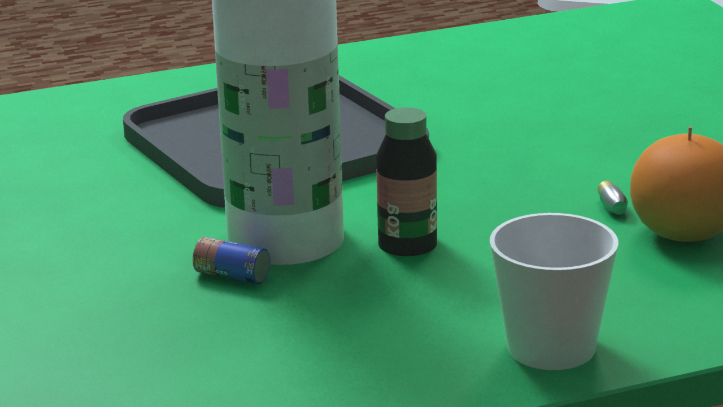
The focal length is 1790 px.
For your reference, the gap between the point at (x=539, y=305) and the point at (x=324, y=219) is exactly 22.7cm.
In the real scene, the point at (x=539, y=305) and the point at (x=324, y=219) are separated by 22.7cm, point to point.
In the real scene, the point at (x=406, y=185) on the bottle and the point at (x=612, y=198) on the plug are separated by 17.3cm, point to point.
